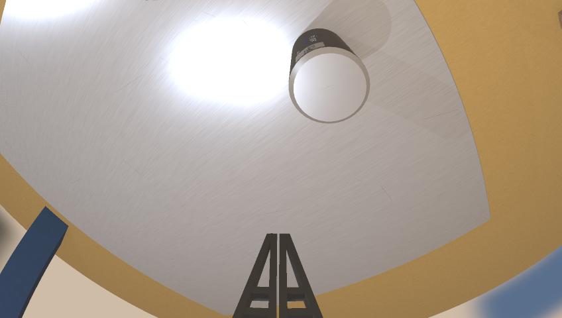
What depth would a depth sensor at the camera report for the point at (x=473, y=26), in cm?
84.2
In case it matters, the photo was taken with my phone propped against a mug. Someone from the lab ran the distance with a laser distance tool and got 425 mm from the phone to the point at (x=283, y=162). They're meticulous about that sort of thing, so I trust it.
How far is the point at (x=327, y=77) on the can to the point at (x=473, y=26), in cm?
131.3
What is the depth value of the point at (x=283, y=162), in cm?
42.5
